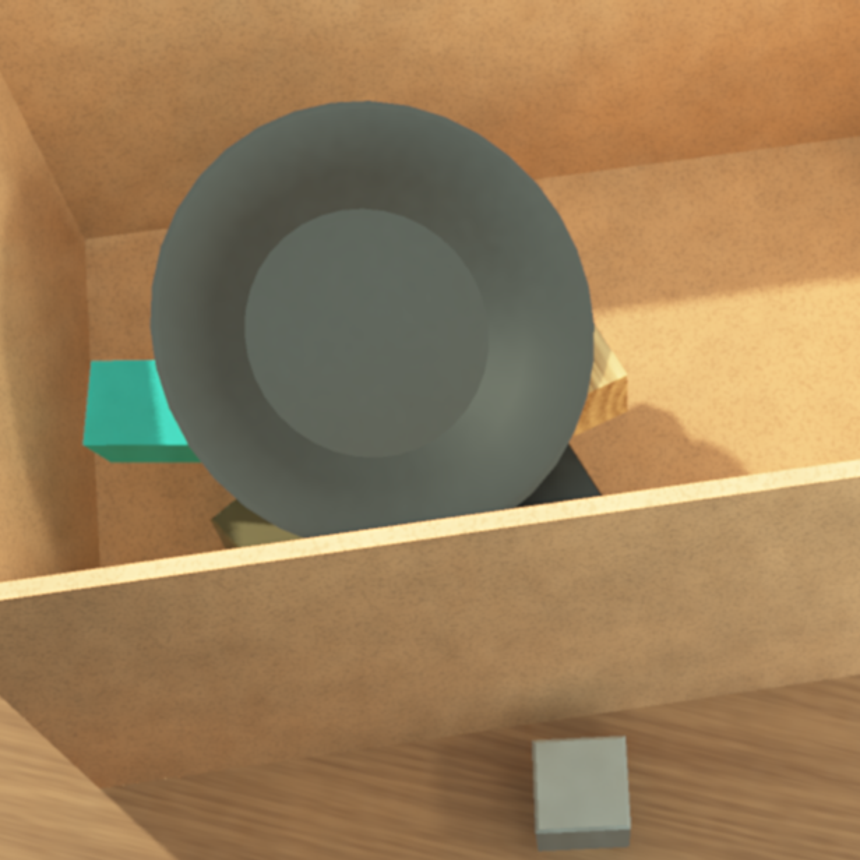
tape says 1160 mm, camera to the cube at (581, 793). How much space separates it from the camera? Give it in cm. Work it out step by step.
Distance = 116.0 cm, as given
There's nothing to calculate: the depth is 116.0 cm.
